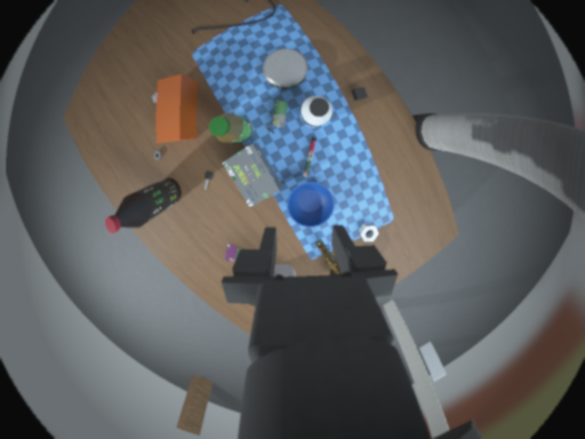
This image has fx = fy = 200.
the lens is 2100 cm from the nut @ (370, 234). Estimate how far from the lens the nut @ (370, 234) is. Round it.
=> About 46 cm, going by the photo. Is 2100 cm a typo?
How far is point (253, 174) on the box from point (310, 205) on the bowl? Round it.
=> approximately 15 cm
